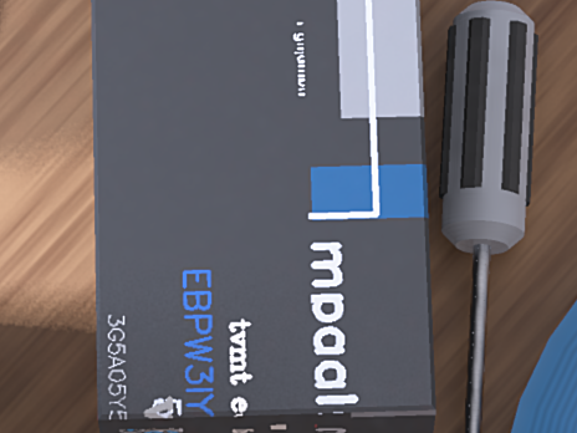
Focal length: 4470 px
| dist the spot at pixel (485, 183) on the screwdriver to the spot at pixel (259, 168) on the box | 0.079 meters. |
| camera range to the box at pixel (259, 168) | 0.847 meters. |
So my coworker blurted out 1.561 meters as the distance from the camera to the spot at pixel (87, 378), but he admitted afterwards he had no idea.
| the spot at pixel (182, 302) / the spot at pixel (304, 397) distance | 0.029 meters. |
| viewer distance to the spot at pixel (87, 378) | 0.918 meters. |
